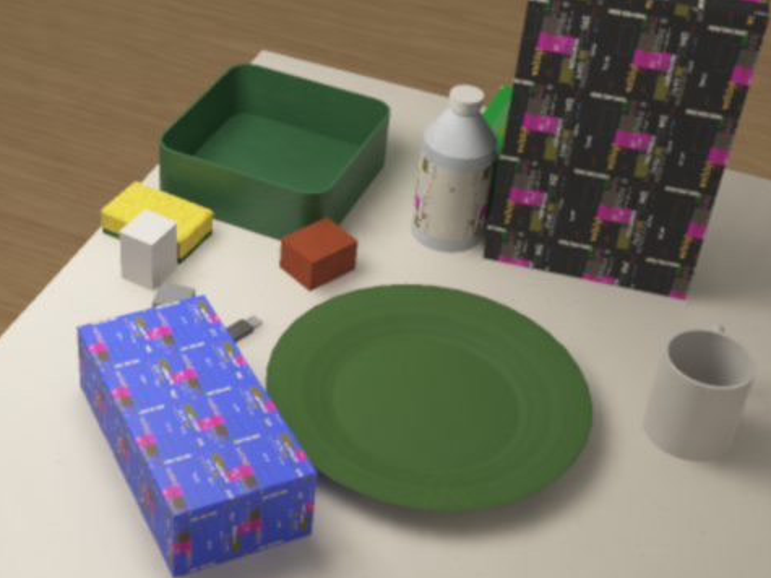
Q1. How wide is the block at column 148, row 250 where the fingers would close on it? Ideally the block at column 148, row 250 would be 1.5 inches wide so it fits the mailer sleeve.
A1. Approximately 2 inches.

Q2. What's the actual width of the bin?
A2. 8.1 inches, roughly.

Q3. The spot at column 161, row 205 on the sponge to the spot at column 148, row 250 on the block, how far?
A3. That's roughly 3.7 inches.

